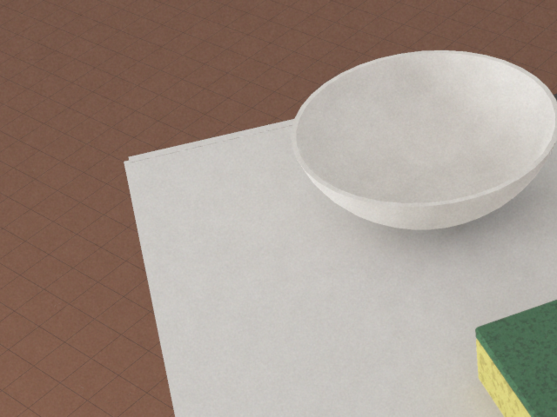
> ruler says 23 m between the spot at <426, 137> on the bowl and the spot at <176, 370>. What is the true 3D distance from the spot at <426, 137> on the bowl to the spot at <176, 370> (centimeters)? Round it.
About 23 cm, going by the photo. Is 23 m a typo?
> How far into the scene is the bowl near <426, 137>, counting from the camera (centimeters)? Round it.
85 cm.
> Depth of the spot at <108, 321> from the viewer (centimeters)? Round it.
171 cm.
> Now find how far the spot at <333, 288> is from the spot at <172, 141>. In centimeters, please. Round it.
125 cm.
